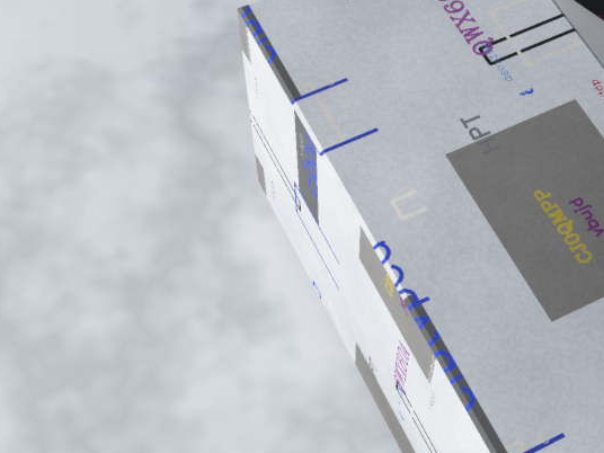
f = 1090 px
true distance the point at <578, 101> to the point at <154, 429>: 127 mm
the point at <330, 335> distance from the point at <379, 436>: 29 mm
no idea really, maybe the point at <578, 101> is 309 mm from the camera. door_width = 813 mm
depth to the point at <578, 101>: 219 mm
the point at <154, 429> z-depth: 266 mm
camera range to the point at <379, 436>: 263 mm
